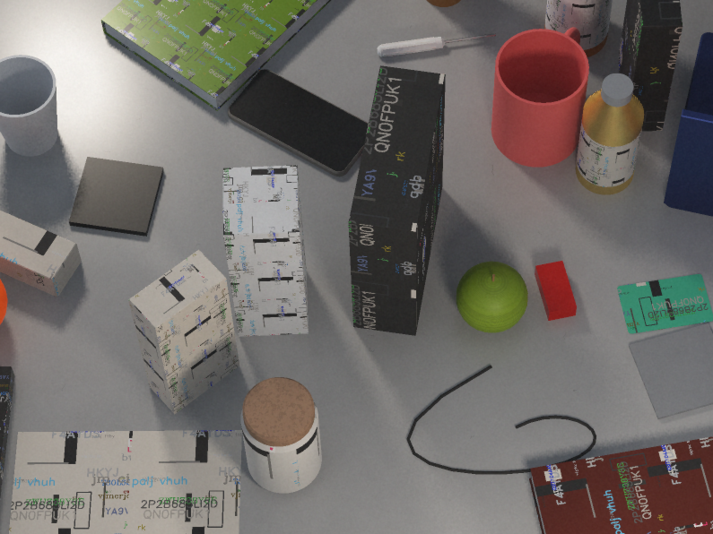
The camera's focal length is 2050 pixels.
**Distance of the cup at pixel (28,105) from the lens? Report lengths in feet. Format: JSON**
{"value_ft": 6.8}

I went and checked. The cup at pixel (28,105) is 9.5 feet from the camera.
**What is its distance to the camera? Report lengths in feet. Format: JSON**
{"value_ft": 9.5}

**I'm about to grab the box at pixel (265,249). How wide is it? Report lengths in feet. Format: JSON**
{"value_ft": 0.3}

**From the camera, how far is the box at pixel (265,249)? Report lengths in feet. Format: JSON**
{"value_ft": 8.4}

